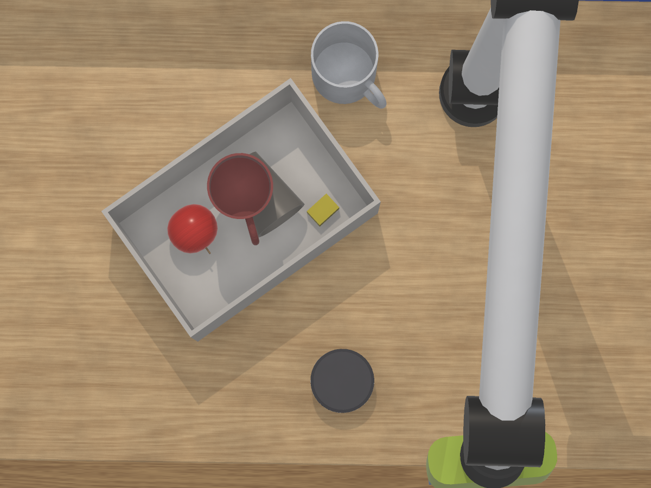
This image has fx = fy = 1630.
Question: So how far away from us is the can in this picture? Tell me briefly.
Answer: The camera depth at the can is 2.16 m.

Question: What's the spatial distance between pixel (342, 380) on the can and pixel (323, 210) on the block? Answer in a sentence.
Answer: The straight-line distance between pixel (342, 380) on the can and pixel (323, 210) on the block is 0.23 m.

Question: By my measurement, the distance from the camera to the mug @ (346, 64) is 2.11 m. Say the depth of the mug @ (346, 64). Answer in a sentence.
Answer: The distance from the camera to the mug @ (346, 64) is 2.11 m.

